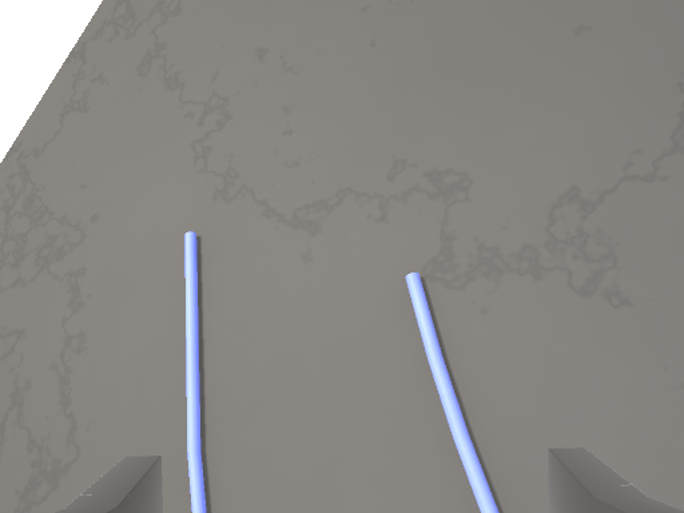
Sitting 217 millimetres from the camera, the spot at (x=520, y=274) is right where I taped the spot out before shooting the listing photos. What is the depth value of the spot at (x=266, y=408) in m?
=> 0.235
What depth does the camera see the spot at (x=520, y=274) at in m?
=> 0.217
